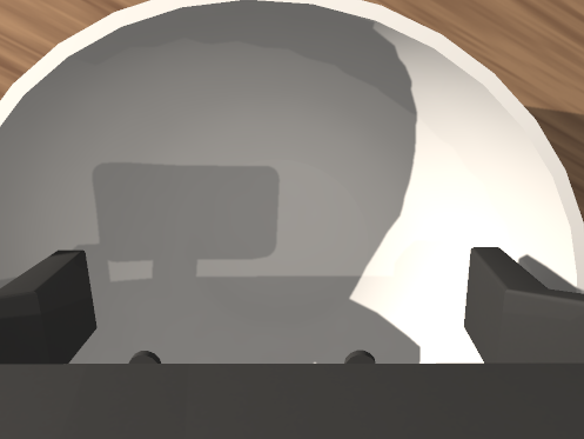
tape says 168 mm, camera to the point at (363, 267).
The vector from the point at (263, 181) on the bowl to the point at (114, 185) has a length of 46 mm.
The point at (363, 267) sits 168 mm from the camera.
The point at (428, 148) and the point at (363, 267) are 50 mm apart.
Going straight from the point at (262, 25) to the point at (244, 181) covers 59 mm.
